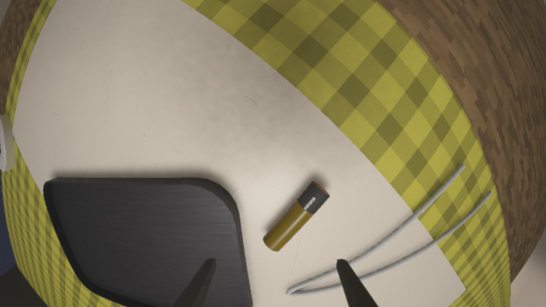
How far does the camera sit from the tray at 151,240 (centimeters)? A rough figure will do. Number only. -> 14
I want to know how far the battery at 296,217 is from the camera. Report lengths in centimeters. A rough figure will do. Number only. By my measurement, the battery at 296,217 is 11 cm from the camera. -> 11
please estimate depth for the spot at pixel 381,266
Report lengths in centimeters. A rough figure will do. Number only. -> 13
